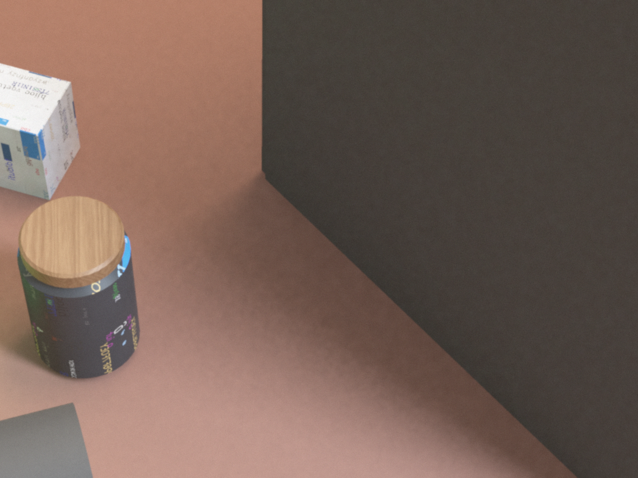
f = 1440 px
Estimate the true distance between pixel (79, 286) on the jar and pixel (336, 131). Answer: about 218 mm
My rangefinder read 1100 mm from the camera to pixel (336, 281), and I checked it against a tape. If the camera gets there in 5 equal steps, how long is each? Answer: 220 mm
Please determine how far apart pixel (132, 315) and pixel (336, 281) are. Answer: about 168 mm
